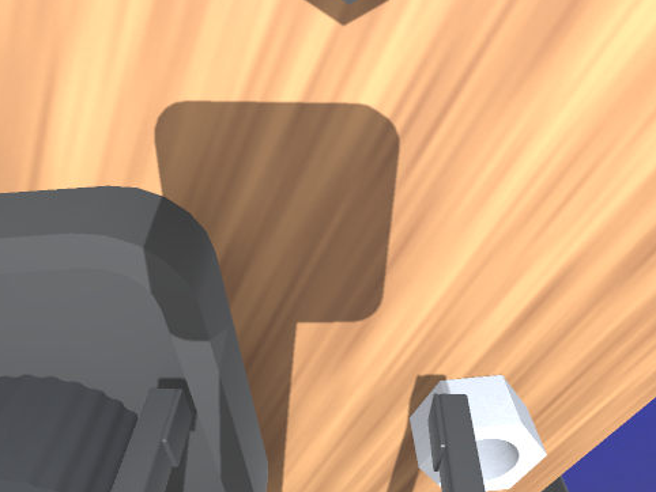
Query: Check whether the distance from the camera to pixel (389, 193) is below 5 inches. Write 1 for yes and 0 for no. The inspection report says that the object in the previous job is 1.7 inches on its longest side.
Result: 1
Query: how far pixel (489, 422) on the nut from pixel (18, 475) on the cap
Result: 4.5 inches
